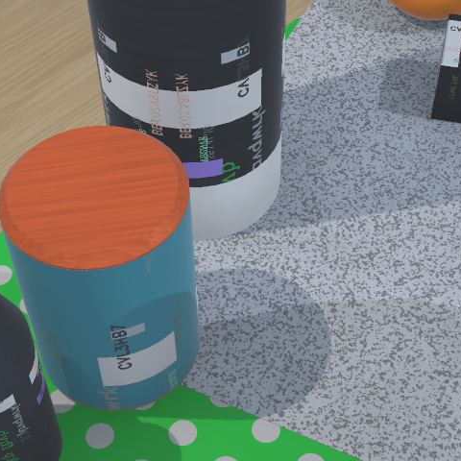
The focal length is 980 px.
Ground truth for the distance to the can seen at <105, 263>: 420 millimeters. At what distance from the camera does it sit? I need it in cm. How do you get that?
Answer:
Depth ~ 42.0 cm (your figure)
Answer: 42.0 cm
